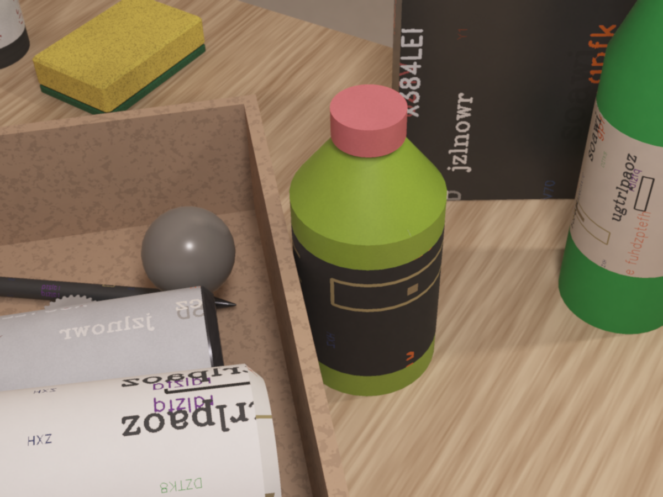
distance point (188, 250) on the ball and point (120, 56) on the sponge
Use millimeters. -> 234
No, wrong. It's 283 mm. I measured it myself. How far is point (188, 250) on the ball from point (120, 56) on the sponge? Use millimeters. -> 283
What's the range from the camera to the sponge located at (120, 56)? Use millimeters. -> 739
